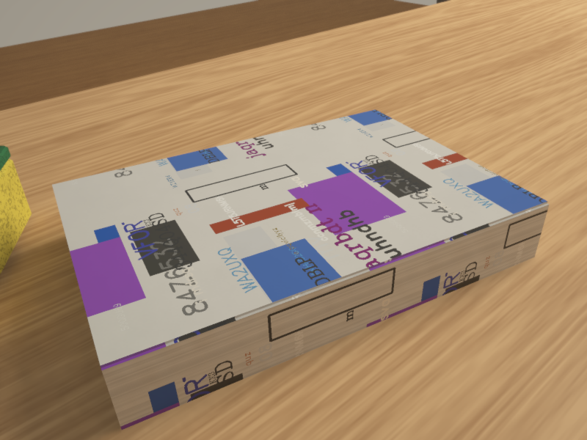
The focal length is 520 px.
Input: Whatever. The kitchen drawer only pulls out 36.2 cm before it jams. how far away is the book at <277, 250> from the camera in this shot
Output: 19.1 cm
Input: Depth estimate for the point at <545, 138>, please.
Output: 33.3 cm
